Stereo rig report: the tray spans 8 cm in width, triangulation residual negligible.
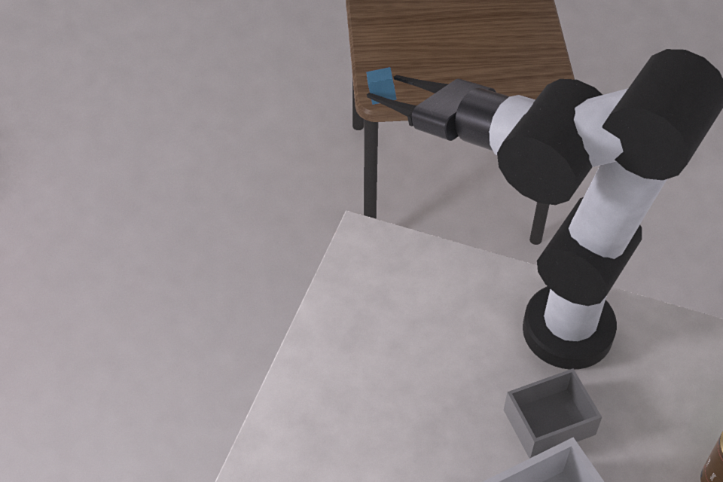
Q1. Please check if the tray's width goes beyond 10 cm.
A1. No

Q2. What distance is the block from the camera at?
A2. 106 cm

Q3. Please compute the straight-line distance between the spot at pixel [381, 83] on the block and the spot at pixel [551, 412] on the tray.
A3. 36 cm

